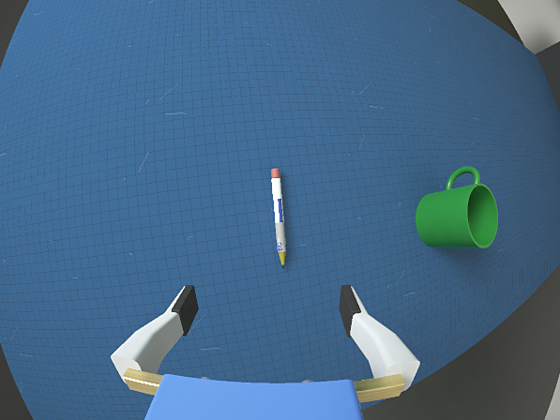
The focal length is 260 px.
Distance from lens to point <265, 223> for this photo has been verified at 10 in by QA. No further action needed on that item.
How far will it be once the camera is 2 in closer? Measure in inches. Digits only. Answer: 8
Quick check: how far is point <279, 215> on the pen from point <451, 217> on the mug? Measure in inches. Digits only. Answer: 7
